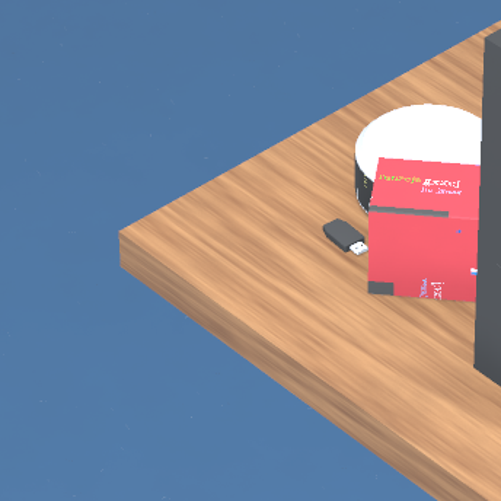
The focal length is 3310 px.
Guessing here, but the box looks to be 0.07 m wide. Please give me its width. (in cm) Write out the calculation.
Depth ≈ 180.4 cm
Endpoints: (368, 227), (477, 231)
Size in the image = √((477 − 368)² + (231 − 227)²) = 109 px
True size = depth × size in the image / focal length = 180.4 × 109 / 3310 = 5.9 cm
